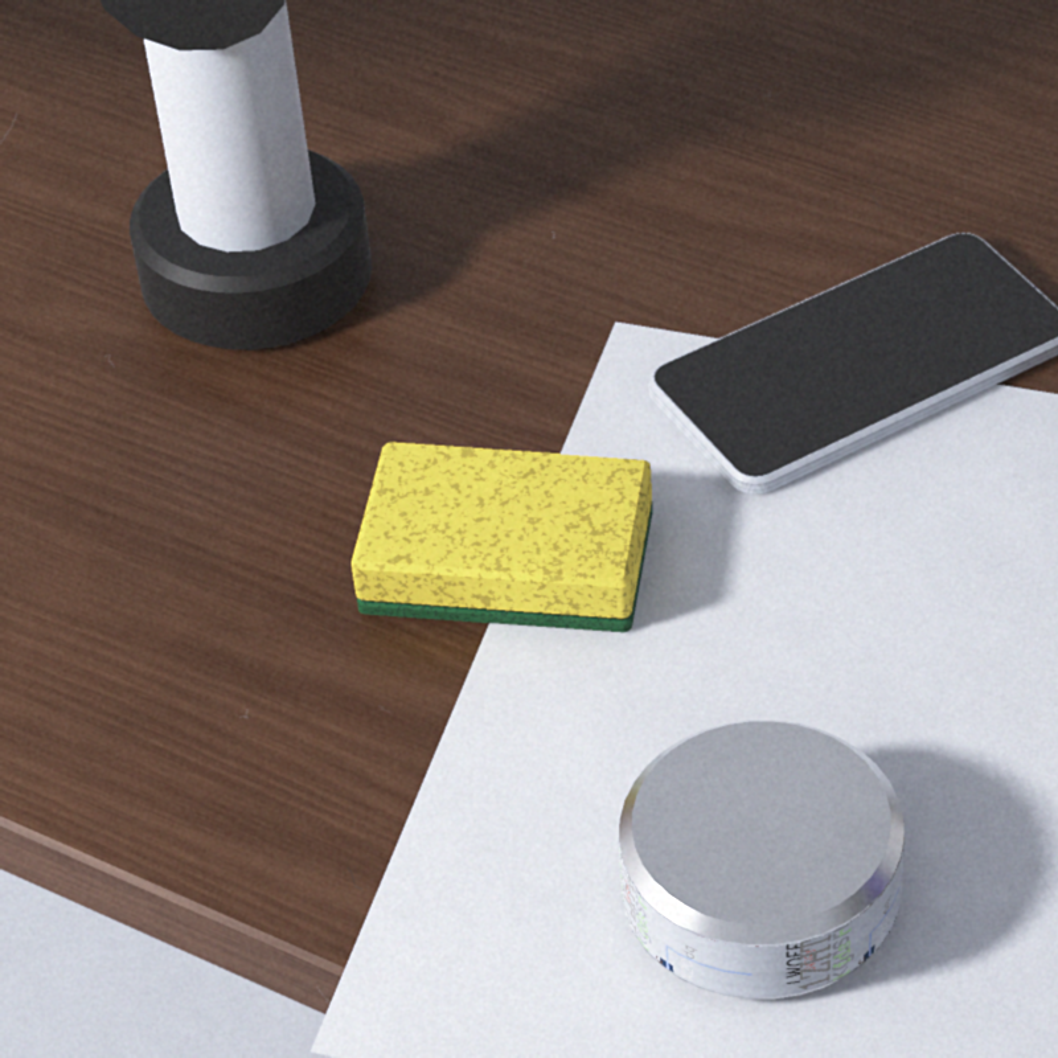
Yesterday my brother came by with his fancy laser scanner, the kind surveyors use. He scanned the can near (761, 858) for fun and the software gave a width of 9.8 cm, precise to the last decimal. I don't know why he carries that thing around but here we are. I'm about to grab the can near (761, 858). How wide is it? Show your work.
Real size = 9.8 cm (from the question)
There's nothing to calculate: the width is 9.8 cm.
